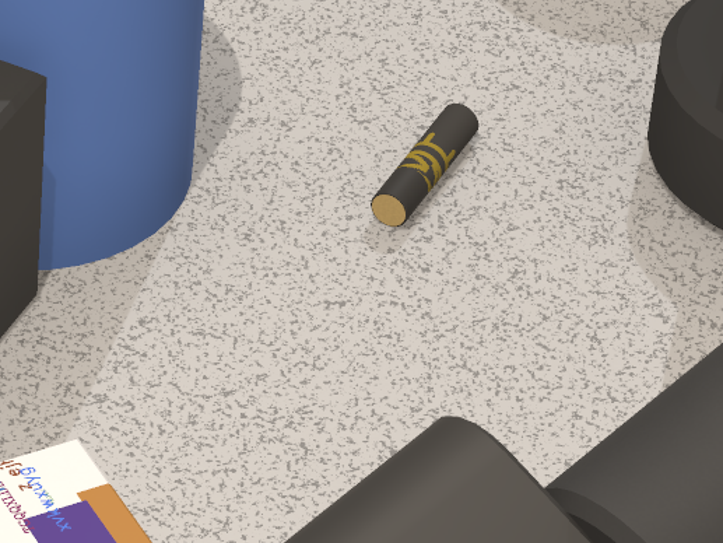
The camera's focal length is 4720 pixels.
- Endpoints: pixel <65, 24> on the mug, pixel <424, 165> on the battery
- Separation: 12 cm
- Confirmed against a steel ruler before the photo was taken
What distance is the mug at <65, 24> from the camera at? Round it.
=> 113 cm
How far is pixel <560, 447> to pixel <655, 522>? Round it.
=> 23 cm
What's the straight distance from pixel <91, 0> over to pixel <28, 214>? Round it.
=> 6 cm
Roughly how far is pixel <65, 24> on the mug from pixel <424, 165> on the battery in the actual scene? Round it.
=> 12 cm
